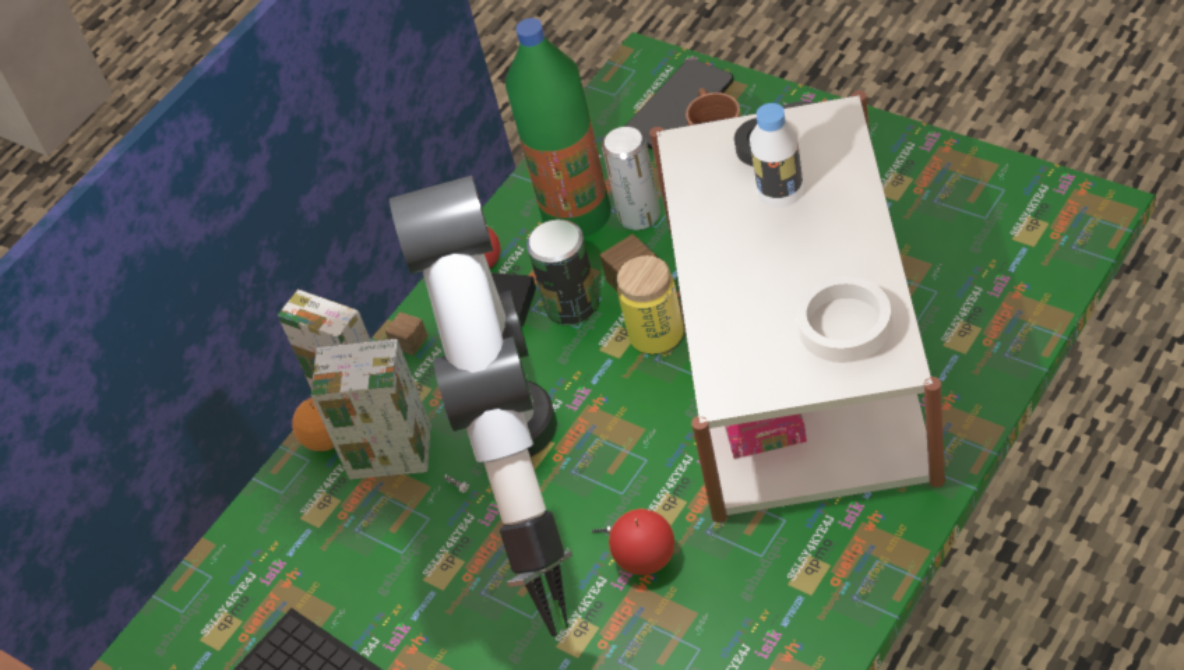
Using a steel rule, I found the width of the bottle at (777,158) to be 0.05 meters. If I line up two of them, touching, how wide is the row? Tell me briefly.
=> Going by the figure you gave, it's 0.1 meters.
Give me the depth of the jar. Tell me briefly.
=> 2.09 meters.
